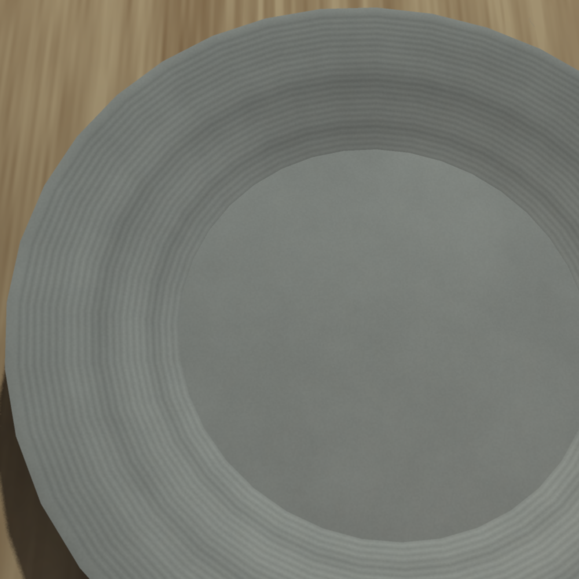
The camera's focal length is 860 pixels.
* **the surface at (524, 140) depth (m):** 0.3
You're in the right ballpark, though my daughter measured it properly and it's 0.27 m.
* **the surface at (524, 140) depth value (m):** 0.27
